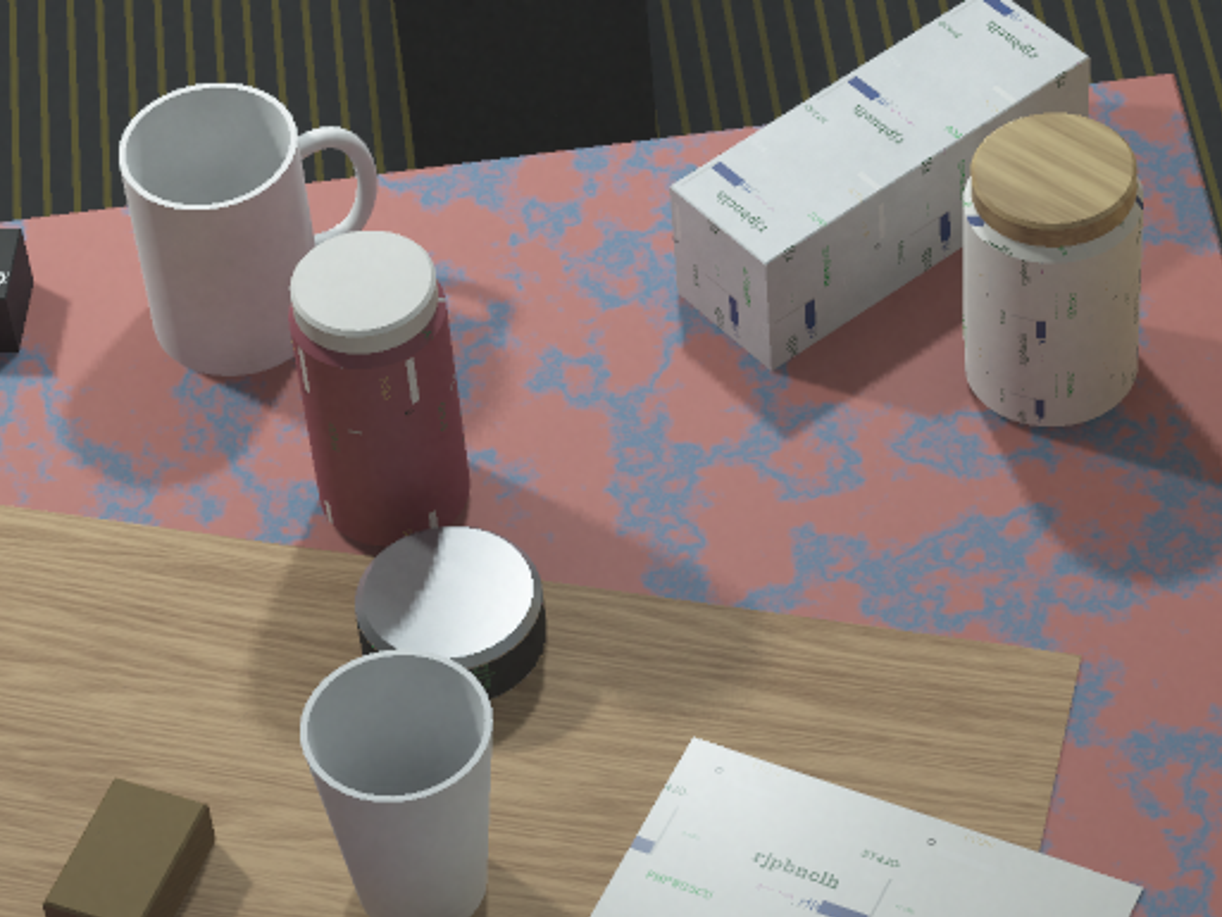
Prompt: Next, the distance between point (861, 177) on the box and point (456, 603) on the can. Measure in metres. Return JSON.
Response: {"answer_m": 0.29}

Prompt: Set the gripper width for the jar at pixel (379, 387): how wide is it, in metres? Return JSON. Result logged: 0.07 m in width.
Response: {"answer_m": 0.07}

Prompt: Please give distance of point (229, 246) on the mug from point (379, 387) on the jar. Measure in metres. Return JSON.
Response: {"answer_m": 0.15}

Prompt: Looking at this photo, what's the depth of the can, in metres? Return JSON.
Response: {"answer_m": 2.03}

